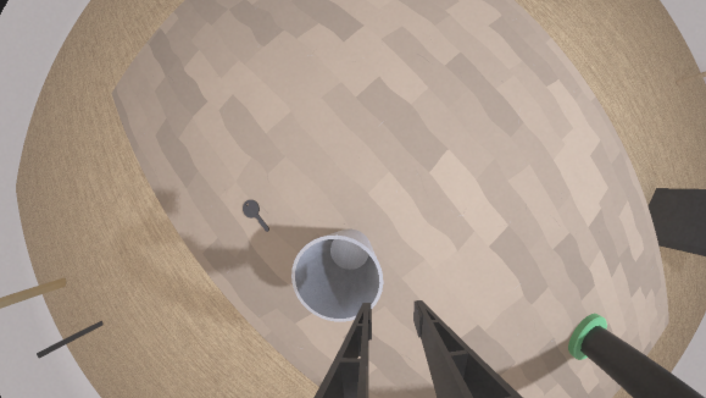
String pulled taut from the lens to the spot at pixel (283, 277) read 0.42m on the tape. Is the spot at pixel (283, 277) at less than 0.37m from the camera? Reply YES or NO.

NO

